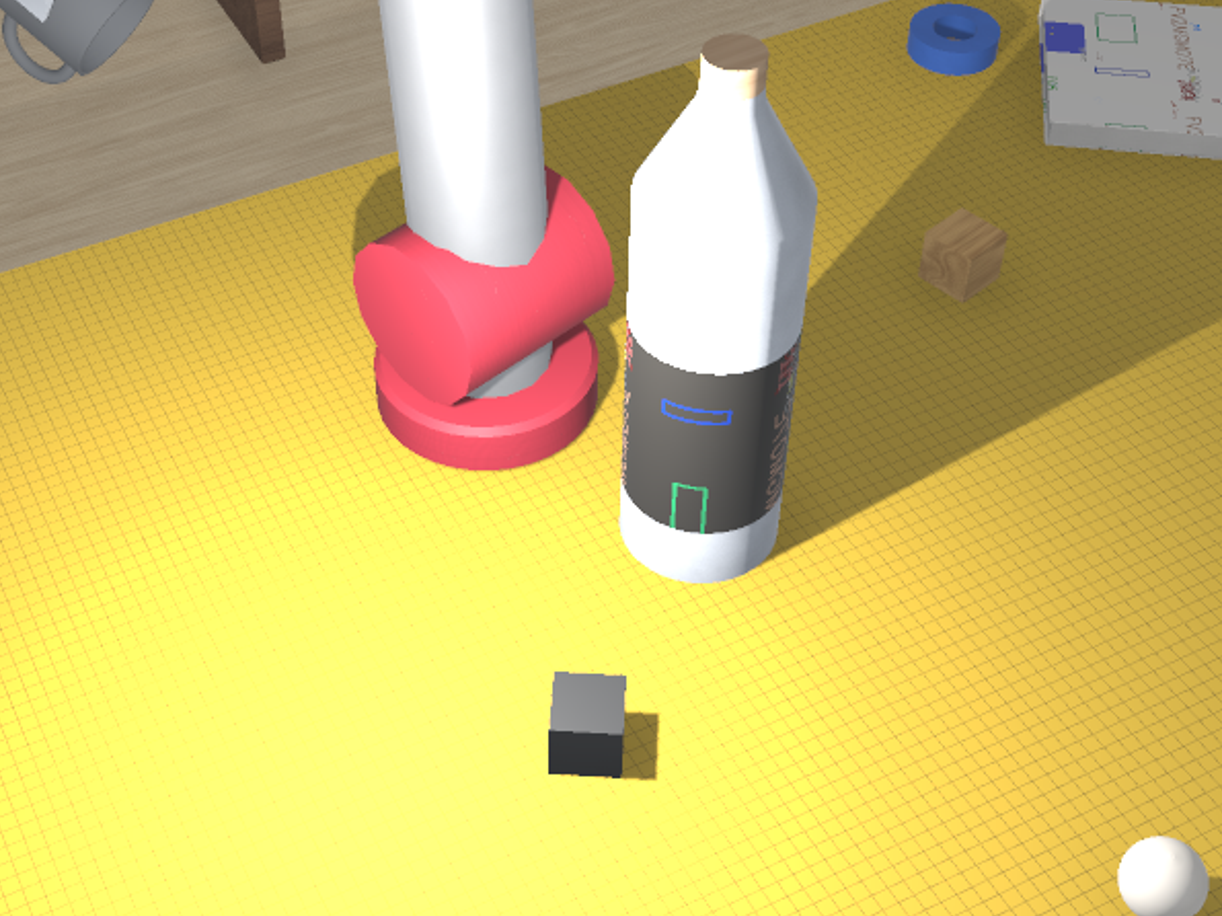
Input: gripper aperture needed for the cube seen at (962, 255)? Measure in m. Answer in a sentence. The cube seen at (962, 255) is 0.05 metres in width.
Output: The cube seen at (962, 255) has a width of 0.05 metres.
